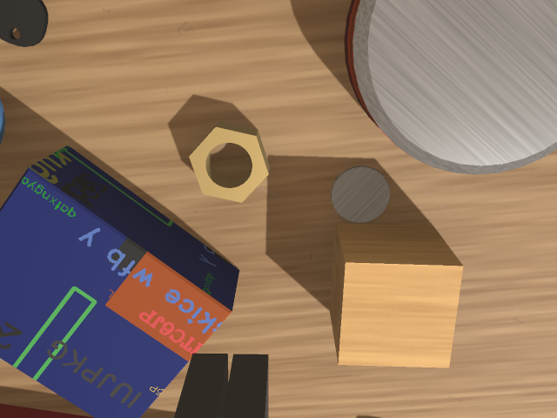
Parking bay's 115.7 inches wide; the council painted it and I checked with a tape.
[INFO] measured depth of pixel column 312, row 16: 8 inches
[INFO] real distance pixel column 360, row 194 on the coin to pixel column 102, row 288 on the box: 4 inches
